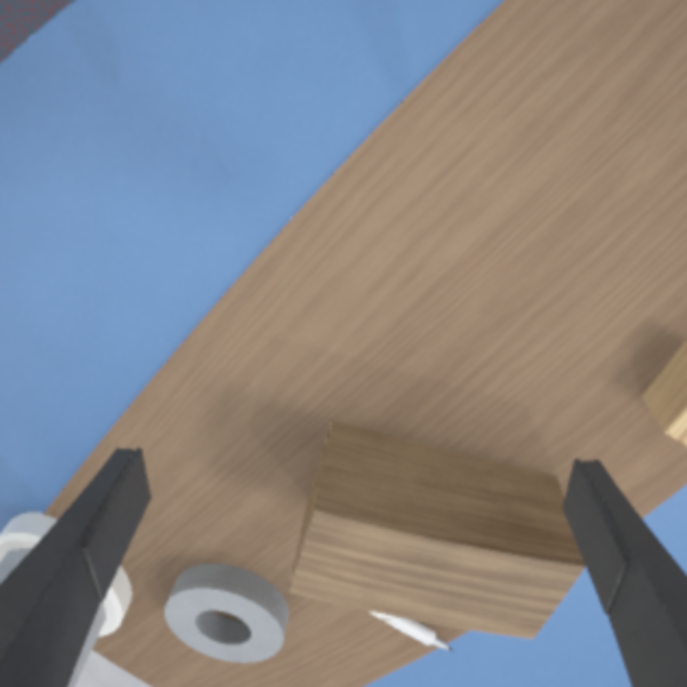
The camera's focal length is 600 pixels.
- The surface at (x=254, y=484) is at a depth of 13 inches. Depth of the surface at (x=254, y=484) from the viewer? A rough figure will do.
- 13 inches
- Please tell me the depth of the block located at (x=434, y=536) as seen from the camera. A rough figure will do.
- 10 inches
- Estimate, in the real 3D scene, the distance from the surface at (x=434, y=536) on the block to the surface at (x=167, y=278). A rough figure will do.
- 7 inches
